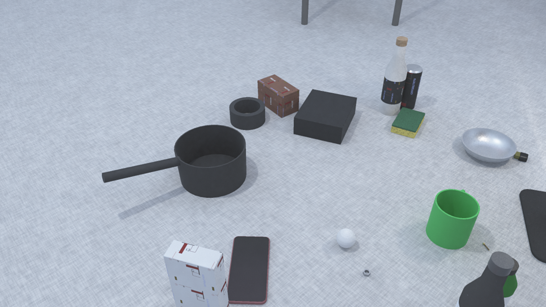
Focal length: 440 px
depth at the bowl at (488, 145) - 1.188 metres
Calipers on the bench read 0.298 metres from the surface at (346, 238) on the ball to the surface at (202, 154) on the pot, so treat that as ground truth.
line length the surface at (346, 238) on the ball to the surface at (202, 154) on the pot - 0.298 metres
